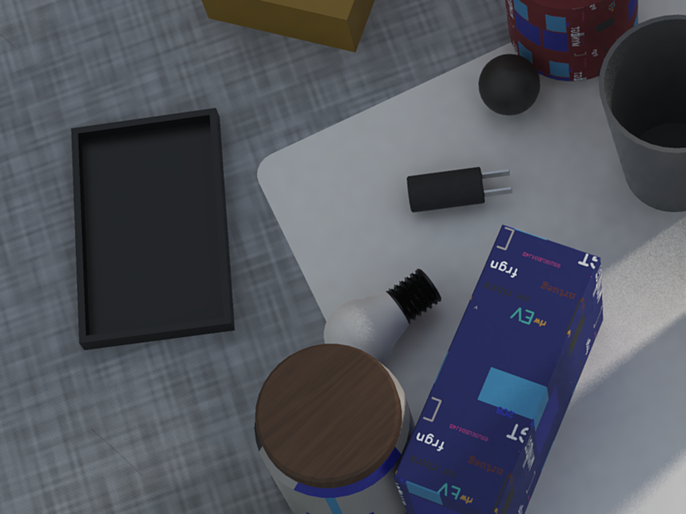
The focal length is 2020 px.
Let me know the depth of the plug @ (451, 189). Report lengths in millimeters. 1279 millimeters
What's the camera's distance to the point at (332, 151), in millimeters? 1324 millimeters
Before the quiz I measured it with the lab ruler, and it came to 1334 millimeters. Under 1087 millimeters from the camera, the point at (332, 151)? No
